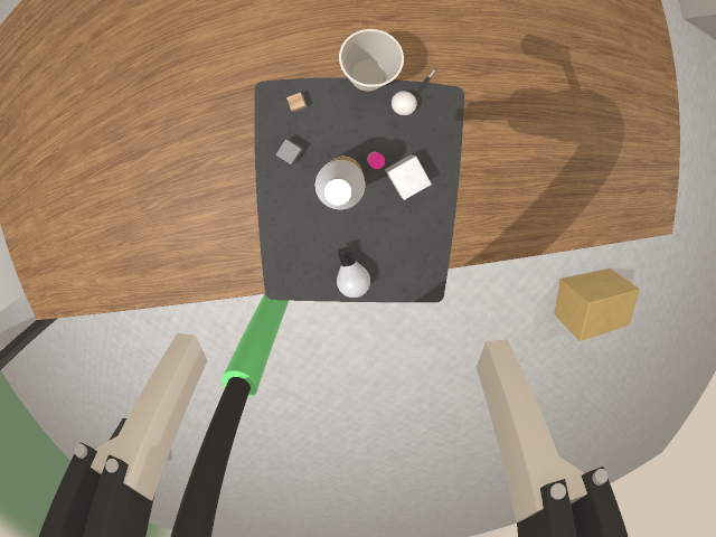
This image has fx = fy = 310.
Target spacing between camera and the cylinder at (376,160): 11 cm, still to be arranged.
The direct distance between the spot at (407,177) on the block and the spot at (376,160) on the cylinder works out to 5.5 cm.
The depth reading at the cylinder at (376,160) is 43.2 cm.
